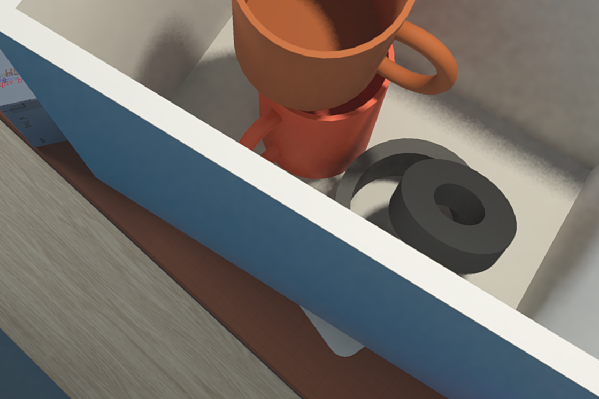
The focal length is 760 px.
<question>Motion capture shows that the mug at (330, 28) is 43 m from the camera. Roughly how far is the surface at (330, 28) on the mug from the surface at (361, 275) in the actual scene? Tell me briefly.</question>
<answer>That's roughly 16.5 cm.</answer>
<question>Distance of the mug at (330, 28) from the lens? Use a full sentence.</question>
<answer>Roughly 42.6 cm. The 43 m figure must have the wrong number or unit.</answer>
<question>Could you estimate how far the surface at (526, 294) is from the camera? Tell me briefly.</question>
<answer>It's about 50 cm away.</answer>
